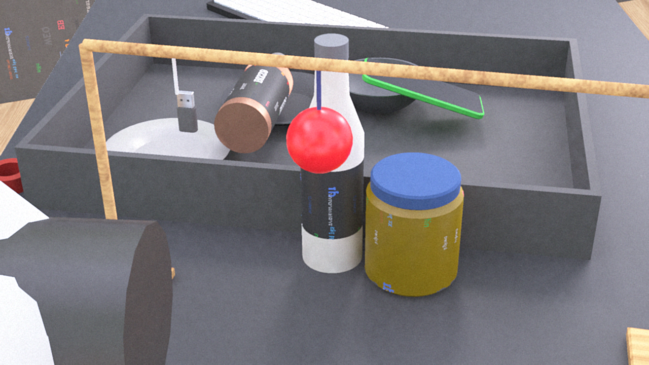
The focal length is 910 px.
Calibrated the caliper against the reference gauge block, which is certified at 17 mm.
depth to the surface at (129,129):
1116 mm
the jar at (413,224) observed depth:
808 mm
